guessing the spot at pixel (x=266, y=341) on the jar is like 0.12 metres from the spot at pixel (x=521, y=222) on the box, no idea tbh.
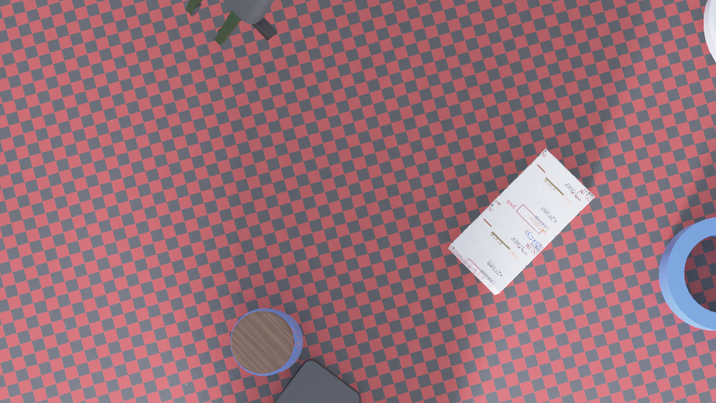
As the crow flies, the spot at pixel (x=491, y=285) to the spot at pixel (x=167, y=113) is 0.37 metres.
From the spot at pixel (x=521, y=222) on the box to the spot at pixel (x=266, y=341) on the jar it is 0.26 metres.
